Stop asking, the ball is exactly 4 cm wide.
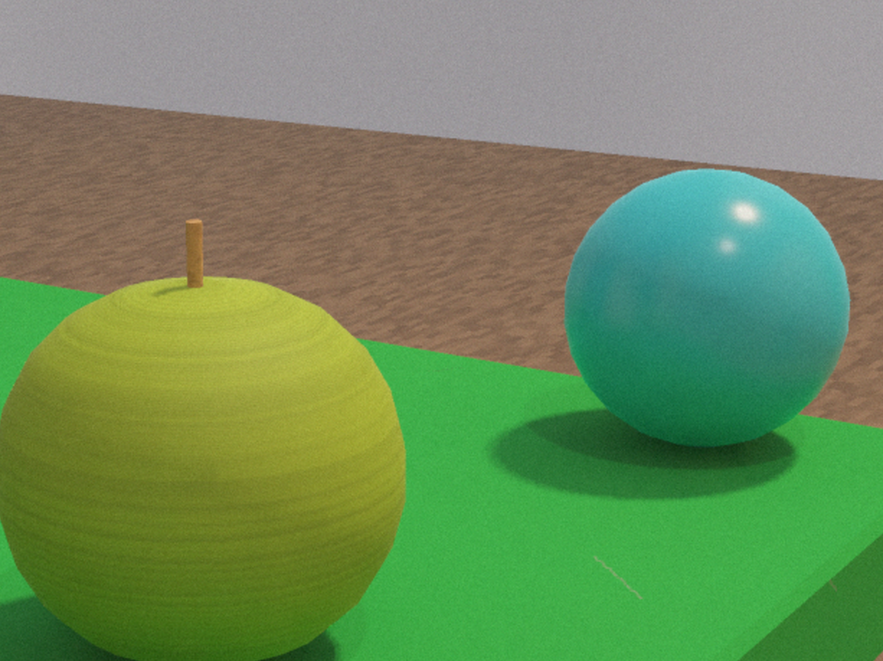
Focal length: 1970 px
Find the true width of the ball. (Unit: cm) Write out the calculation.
True size ≈ 4.0 cm (as stated)
Answer: 4.0 cm
